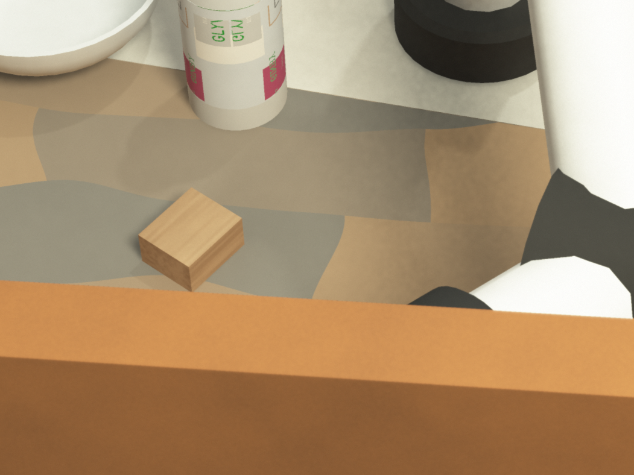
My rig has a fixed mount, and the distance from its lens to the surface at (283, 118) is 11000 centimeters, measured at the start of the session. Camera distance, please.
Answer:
11000 centimeters can't be right. It looks like about 104 centimeters.
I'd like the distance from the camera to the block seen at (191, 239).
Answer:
96 centimeters
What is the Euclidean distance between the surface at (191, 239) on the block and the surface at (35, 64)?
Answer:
13 centimeters
